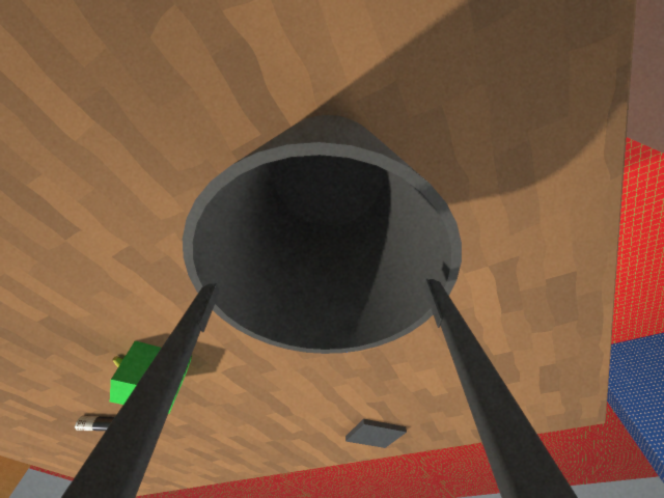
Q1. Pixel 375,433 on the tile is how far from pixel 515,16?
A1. That's roughly 383 millimeters.

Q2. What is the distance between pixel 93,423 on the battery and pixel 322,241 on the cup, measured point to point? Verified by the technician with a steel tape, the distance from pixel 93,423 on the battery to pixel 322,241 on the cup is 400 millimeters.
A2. Straight line: 400 millimeters.

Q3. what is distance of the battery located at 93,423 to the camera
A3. 361 millimeters from the camera.

